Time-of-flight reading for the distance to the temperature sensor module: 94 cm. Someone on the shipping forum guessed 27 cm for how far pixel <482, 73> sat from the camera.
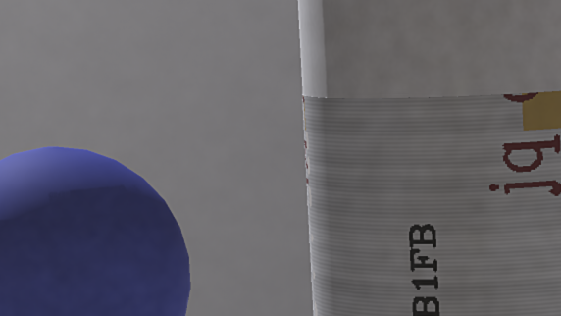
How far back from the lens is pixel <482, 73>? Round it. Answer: 32 cm from the camera.
